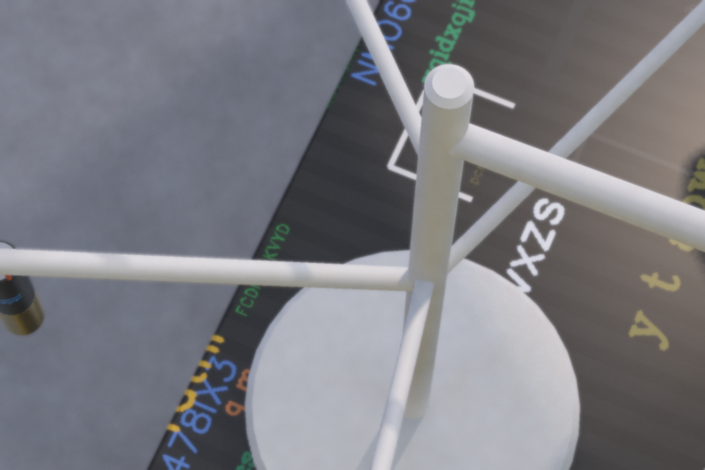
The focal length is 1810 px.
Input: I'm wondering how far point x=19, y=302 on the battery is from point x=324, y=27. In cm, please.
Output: 115.2 cm.
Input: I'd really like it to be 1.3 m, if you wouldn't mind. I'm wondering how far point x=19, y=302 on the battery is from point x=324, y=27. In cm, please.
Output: 115.2 cm.
